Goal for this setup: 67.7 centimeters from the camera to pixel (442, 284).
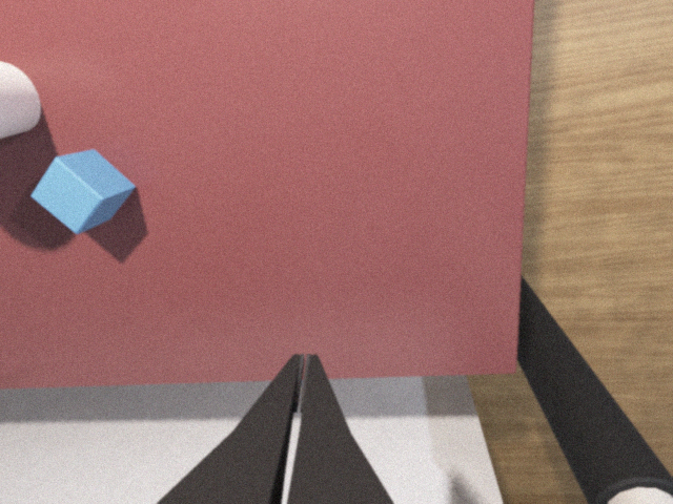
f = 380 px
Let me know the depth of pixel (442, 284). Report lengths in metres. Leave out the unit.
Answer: 0.349
